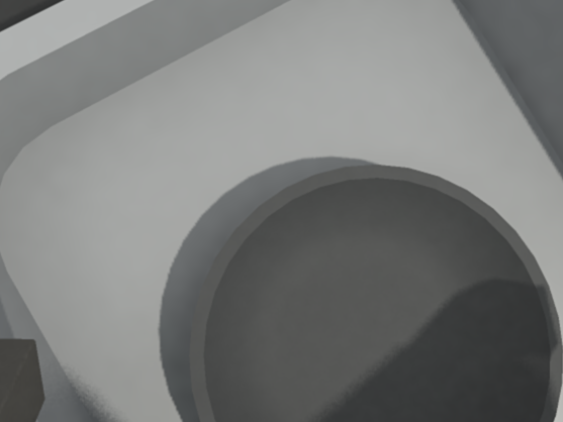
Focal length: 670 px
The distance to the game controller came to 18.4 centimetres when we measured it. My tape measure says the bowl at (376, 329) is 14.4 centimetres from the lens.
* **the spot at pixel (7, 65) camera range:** 11.1 centimetres
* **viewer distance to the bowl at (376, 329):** 14.4 centimetres
